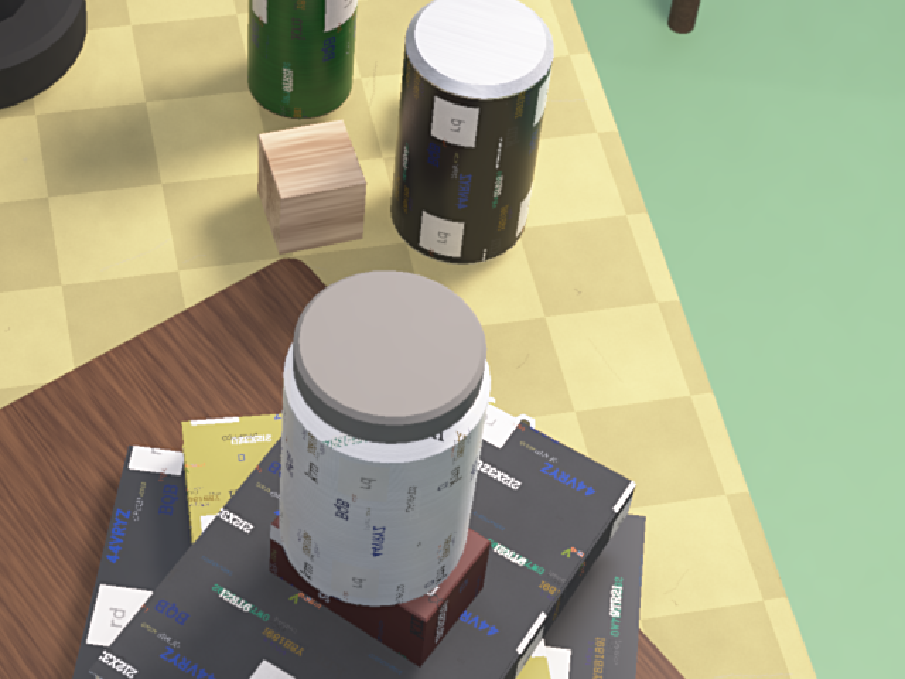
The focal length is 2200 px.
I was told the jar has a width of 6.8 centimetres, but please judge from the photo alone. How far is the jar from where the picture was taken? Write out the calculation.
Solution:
Physical size ≈ 7.0 cm
Endpoints: (281, 434), (480, 441)
Size in the image = √((480 − 281)² + (441 − 434)²) = 199 px
Depth = focal length × physical size ÷ size in the image = 2200 × 7.0 ÷ 199 = 77.4 cm
